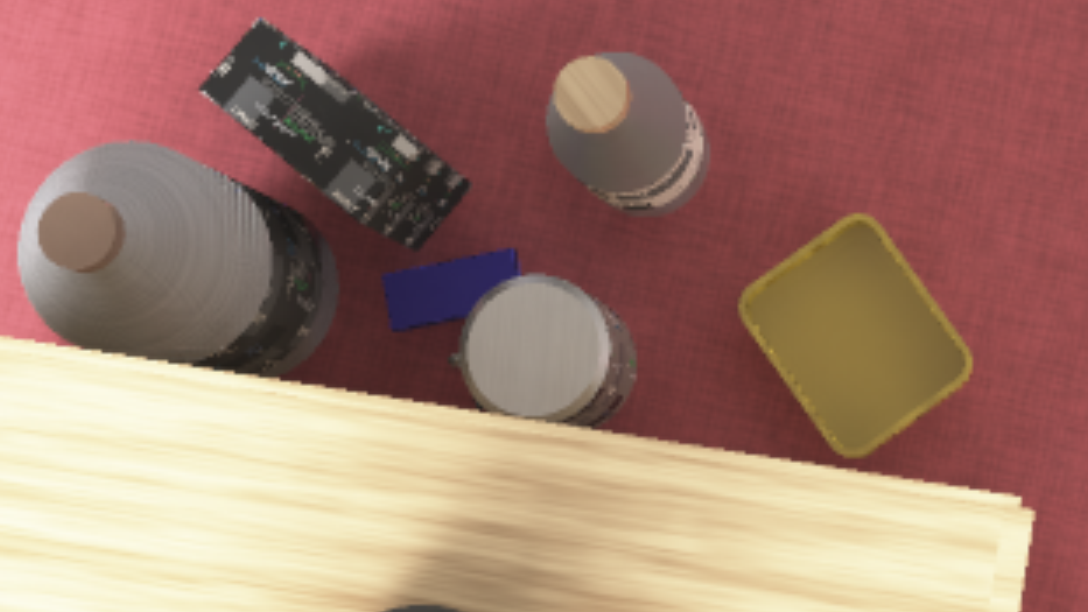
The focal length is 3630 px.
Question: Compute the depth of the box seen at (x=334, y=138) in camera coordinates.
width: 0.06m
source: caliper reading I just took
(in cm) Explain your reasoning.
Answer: Actual size = 6.0 cm (from the question)
Edge pixels: (305, 173), (368, 98)
Size in the image = sqrt((368 - 305)**2 + (173 - 98)**2) = 98 px
Distance = focal length * actual size / size in the image = 3630 * 6.0 / 98 = 222.2 cm
